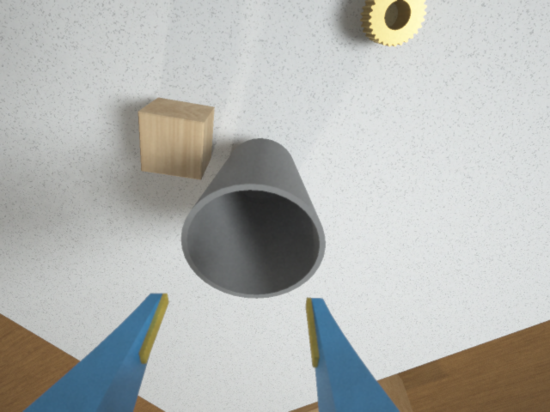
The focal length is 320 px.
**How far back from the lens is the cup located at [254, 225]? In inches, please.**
8.8 inches

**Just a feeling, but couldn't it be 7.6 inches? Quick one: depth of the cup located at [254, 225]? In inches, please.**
8.8 inches

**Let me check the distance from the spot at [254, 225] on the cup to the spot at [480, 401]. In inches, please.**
75.5 inches

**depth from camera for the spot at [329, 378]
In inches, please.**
3.6 inches

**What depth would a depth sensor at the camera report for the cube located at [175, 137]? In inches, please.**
7.4 inches

